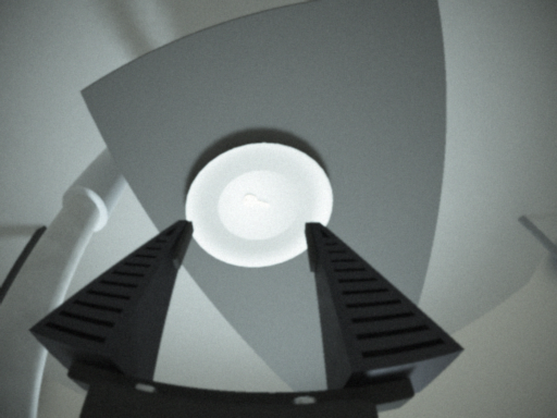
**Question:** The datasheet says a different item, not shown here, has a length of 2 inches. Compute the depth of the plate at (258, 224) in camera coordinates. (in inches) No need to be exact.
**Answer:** 18 inches

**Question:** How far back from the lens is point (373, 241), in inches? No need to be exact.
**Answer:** 21 inches

